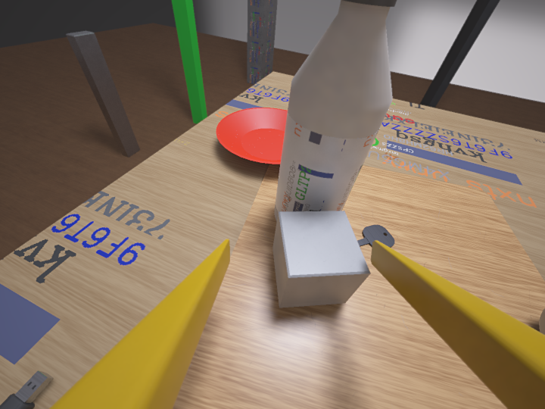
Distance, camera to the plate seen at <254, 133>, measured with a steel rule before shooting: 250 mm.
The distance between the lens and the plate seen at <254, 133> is 250 mm.
